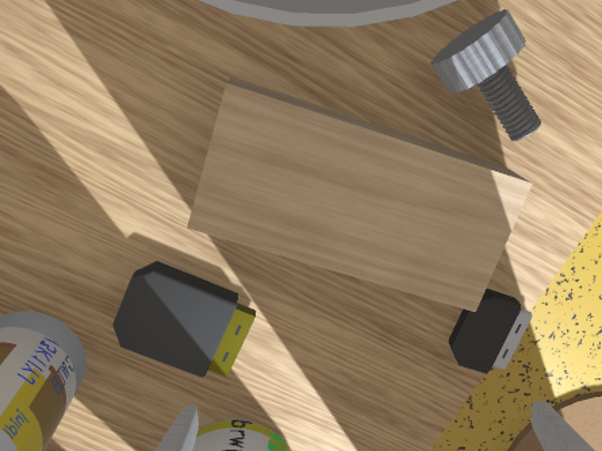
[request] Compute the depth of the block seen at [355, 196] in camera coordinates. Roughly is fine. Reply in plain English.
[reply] 22 cm from the camera.
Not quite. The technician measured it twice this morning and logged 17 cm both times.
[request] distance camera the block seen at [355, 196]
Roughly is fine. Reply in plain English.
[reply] It's 17 cm, as stated.
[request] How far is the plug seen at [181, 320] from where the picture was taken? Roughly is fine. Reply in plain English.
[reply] The camera is 19 cm from the plug seen at [181, 320].
